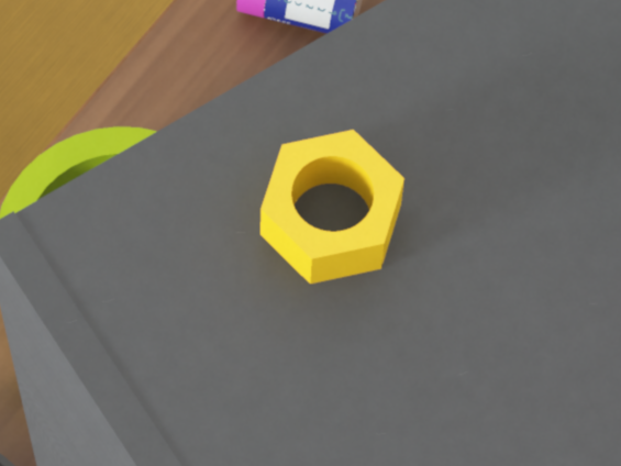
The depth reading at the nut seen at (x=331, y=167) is 70.1 cm.
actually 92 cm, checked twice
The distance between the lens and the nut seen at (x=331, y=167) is 92 cm.
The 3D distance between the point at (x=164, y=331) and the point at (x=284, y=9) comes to 63.7 cm.
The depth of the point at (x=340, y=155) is 91.2 cm.
